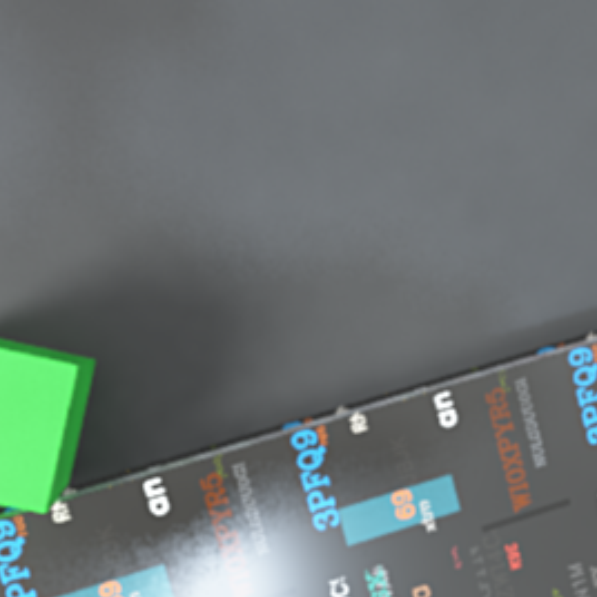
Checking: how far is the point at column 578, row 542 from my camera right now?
185 mm
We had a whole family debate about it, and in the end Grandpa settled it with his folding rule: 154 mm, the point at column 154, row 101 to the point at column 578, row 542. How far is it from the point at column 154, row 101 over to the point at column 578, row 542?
154 mm
